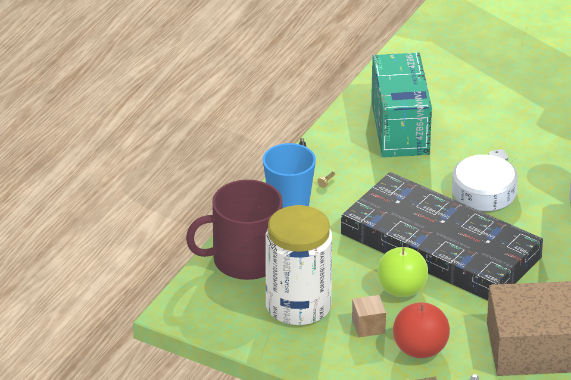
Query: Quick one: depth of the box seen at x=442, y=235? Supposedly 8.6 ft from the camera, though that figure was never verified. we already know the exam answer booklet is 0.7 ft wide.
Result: 11.3 ft or so.
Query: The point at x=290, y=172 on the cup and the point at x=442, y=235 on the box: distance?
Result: Close to 0.7 ft.
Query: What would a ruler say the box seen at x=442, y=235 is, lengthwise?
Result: Looks like 0.8 ft.
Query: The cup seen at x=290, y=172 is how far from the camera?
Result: Approximately 11.5 ft.
